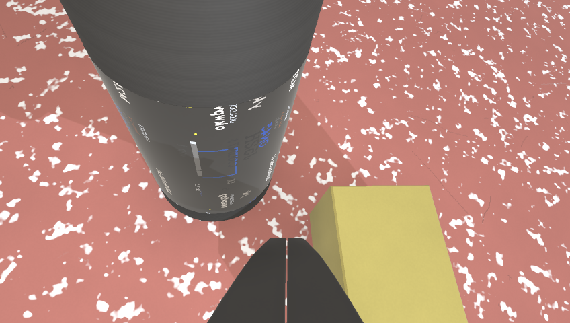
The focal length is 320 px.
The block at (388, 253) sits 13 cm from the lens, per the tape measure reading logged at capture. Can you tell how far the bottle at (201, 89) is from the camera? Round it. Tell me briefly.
That's 7 cm.
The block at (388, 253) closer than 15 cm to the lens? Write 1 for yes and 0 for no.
1
